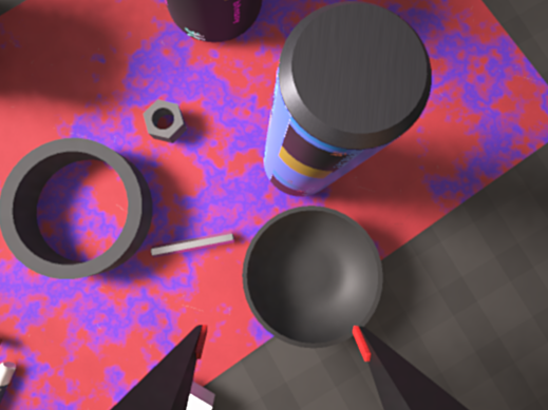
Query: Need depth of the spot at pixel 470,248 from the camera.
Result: Around 9.6 inches
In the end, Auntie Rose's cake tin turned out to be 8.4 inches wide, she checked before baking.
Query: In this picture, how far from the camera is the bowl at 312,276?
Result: Around 9 inches
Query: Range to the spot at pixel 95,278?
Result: Around 8.7 inches
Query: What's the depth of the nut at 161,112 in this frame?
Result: Around 9.1 inches
